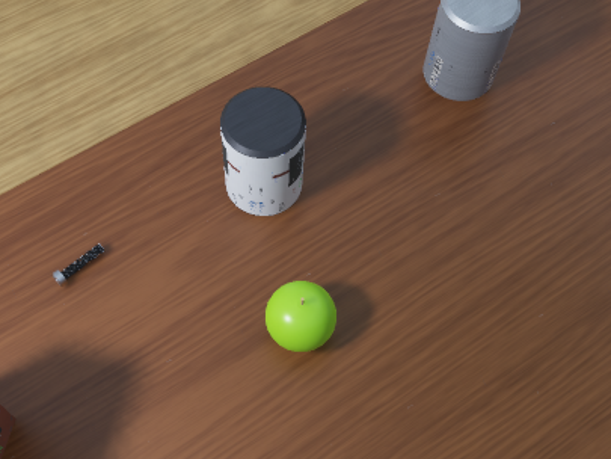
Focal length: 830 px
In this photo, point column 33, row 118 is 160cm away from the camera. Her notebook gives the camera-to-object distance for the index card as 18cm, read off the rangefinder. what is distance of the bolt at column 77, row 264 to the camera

approx. 76.2cm

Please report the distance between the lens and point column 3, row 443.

approx. 68.5cm

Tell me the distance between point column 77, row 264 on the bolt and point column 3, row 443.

approx. 17.2cm

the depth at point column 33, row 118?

160cm

